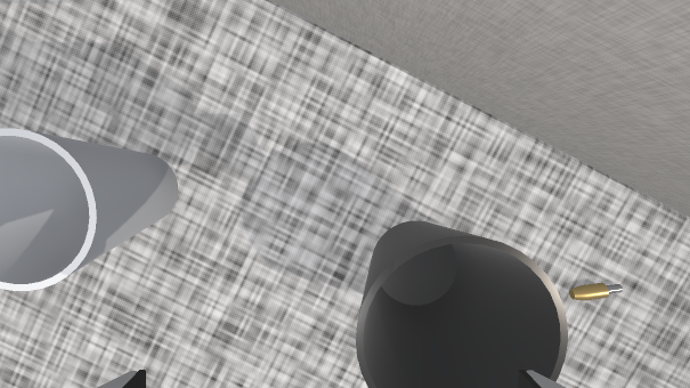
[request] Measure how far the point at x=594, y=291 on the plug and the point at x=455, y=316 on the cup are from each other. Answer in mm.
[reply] 99 mm
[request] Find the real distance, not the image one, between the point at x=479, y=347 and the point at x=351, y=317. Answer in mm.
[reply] 93 mm
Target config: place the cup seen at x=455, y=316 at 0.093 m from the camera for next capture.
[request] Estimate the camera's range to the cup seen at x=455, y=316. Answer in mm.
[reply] 242 mm
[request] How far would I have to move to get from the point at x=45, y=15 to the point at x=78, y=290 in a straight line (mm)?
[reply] 182 mm
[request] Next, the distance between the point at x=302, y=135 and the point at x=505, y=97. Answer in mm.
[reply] 402 mm
